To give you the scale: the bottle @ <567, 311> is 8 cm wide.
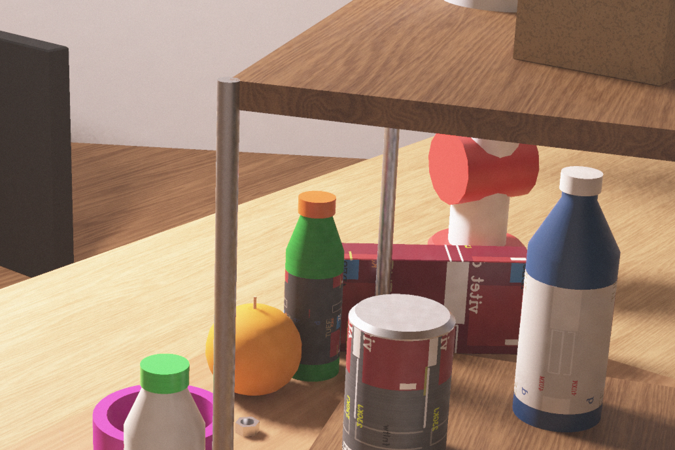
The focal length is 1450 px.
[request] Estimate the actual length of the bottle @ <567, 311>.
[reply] 24 cm
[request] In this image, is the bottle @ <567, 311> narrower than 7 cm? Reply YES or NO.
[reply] NO
